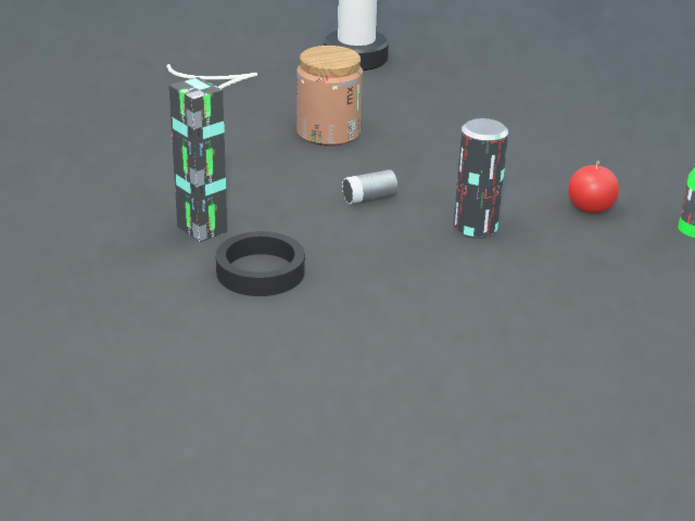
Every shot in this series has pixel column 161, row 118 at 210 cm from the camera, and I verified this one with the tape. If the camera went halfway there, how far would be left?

105 cm

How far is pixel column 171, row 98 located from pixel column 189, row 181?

approx. 12.7 cm

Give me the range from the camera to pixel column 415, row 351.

approx. 150.3 cm

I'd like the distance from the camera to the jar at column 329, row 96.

approx. 196.2 cm

